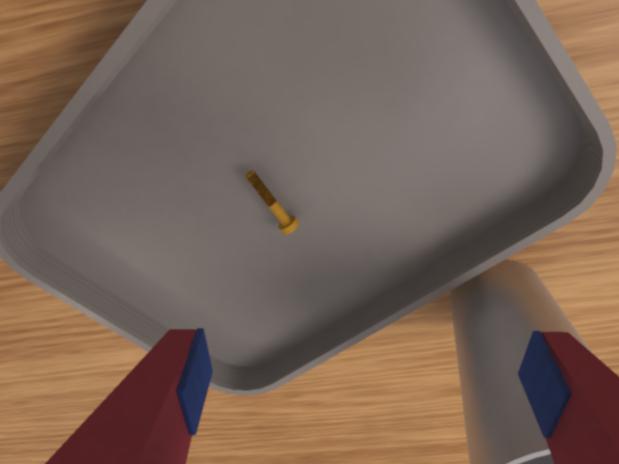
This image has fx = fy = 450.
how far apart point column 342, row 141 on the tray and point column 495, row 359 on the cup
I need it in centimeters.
approximately 10.9 centimetres
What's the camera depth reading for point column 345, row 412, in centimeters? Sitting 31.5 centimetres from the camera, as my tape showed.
31.5 centimetres
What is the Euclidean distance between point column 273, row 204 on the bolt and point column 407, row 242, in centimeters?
approximately 6.8 centimetres
